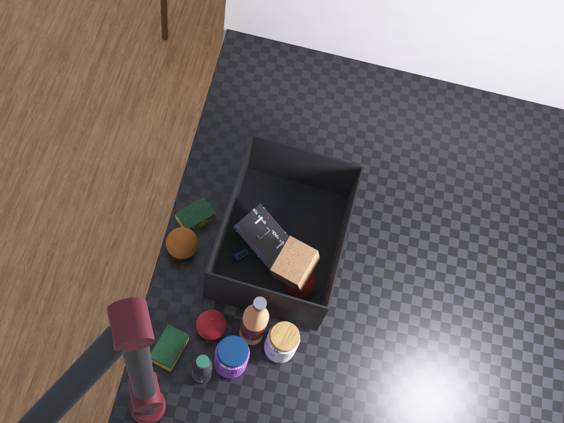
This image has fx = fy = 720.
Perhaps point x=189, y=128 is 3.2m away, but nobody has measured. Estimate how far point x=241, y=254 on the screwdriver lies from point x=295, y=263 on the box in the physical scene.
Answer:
0.2m
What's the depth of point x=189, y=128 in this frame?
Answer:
3.12m
